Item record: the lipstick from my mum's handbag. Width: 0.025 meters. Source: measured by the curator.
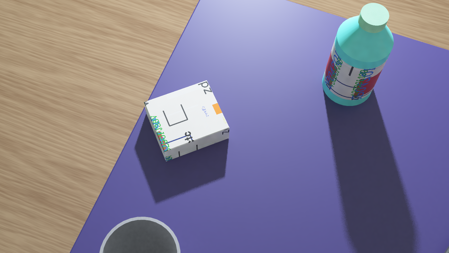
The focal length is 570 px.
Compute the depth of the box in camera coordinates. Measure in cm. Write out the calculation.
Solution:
Actual span: about 8.3 cm
Edge pixels: (154, 132), (219, 107)
Span in the image = sqrt((219 - 154)^2 + (132 - 107)^2) = 70 px
Depth = focal length * actual span / span in the image = 570 * 8.3 / 70 = 67.6 cm
